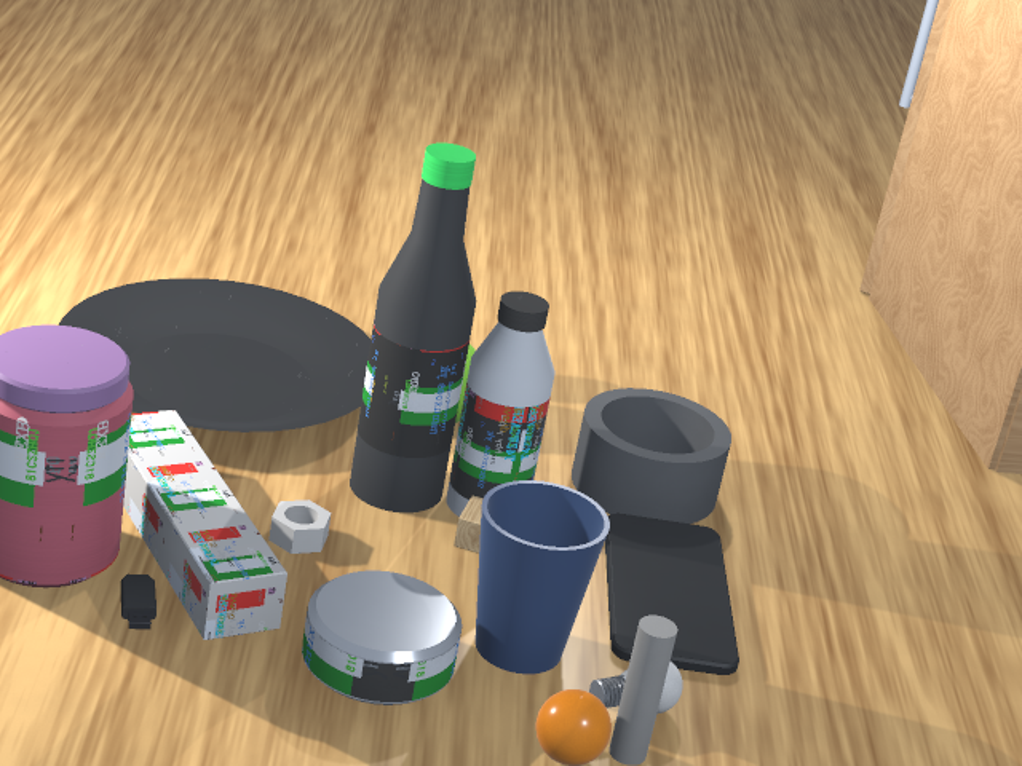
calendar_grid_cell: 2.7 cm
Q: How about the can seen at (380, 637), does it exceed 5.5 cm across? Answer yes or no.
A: Yes.
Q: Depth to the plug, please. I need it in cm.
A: 108.8 cm.
